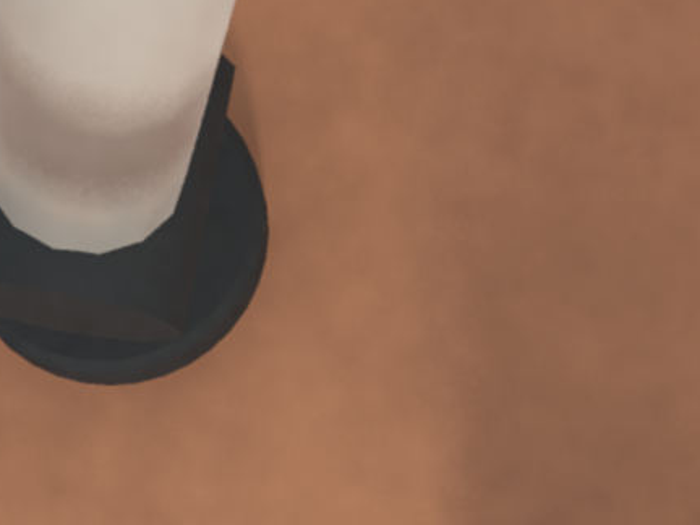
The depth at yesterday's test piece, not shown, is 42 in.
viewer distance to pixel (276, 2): 49.1 in
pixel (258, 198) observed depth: 47.2 in
